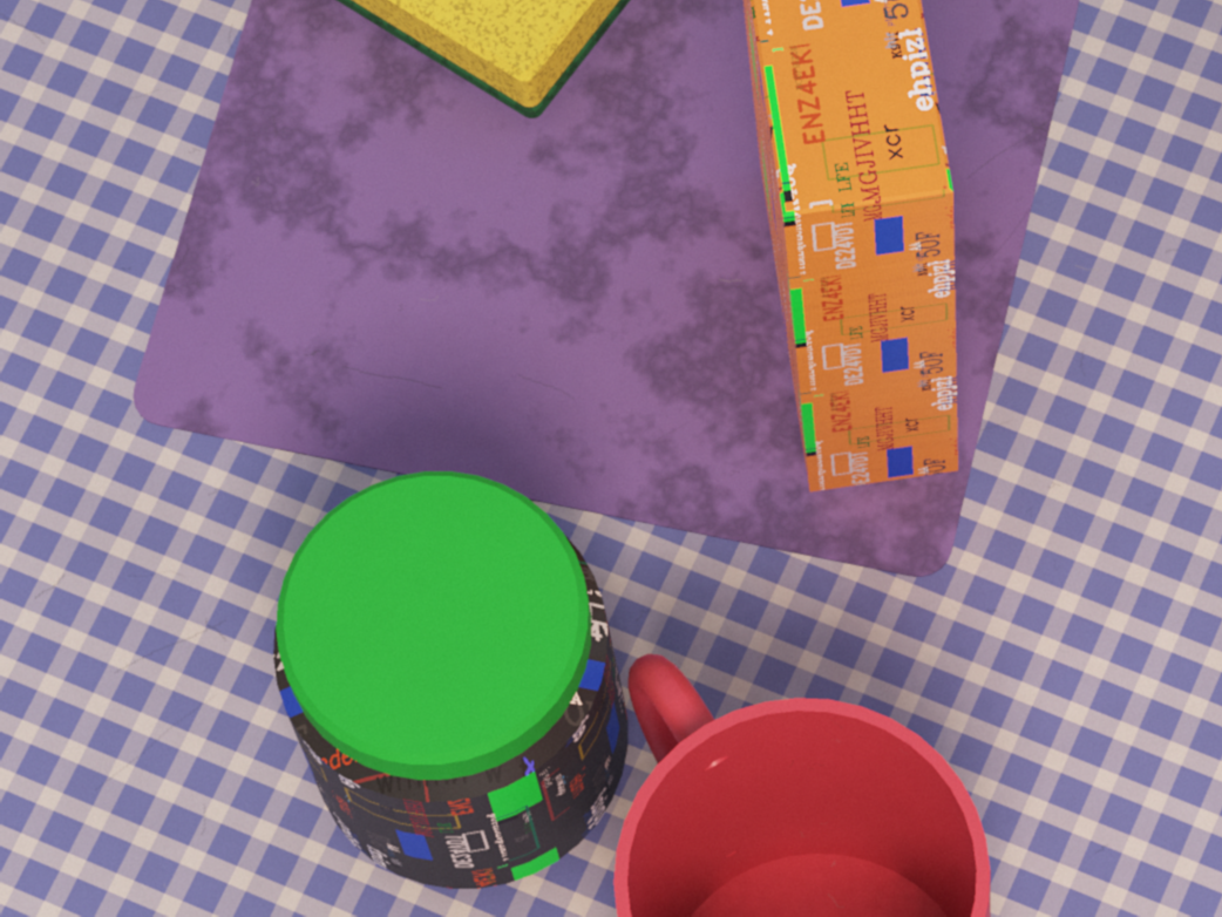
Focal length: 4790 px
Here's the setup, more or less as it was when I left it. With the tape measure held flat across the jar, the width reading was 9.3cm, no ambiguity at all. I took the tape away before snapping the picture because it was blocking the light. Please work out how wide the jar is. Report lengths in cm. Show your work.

Physical size = 9.3 cm (given)
No estimate is needed, so the answer is 9.3 cm.
